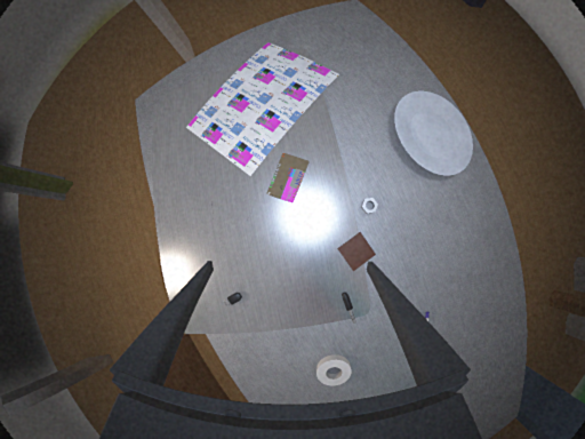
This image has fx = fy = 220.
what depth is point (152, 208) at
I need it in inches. 48.2 inches
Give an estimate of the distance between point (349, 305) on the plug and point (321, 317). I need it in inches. 2.2 inches
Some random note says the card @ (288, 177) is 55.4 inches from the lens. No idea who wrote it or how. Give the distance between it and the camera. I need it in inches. 15.8 inches
